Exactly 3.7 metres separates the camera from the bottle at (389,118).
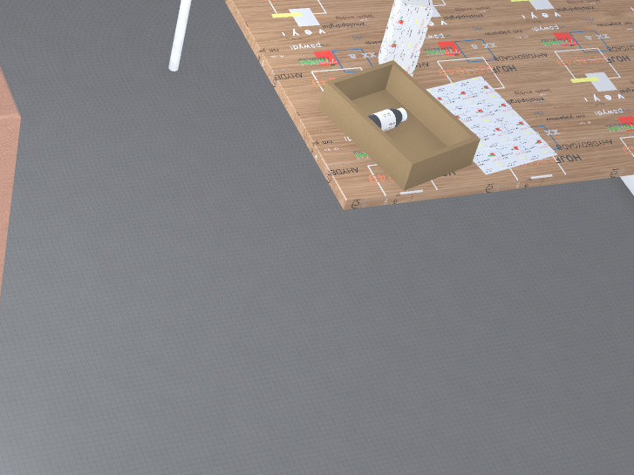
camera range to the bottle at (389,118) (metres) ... 3.7
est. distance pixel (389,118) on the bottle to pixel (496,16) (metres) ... 0.6
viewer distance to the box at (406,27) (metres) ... 3.8
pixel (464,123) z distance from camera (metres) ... 3.8
